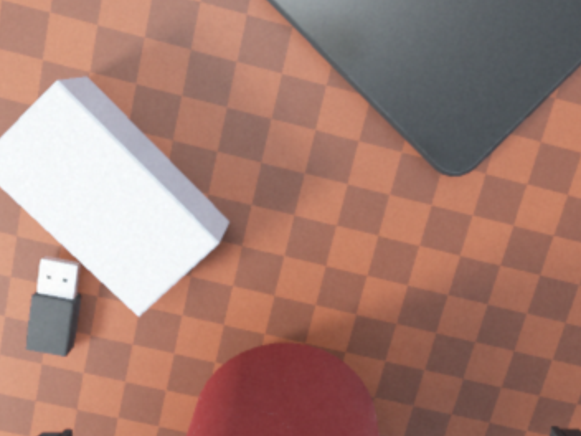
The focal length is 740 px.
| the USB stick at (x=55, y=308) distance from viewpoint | 0.253 m |
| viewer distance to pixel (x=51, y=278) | 0.253 m |
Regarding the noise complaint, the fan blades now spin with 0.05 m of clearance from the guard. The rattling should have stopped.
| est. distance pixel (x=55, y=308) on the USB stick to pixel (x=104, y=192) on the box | 0.054 m |
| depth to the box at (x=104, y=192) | 0.223 m |
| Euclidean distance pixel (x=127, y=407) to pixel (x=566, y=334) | 0.163 m |
